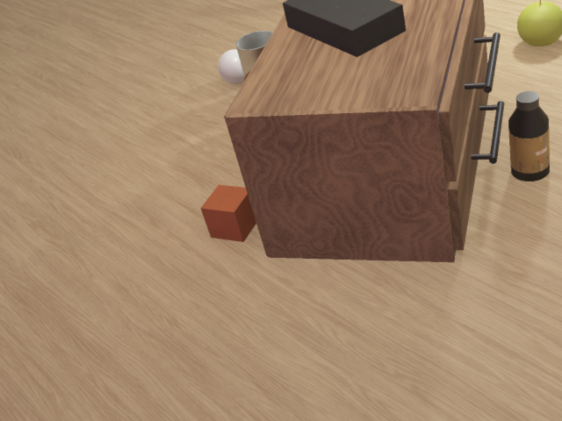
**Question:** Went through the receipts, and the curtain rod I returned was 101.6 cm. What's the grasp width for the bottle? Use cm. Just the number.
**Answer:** 5.1

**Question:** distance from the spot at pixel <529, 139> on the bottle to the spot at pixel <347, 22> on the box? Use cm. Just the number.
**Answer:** 30

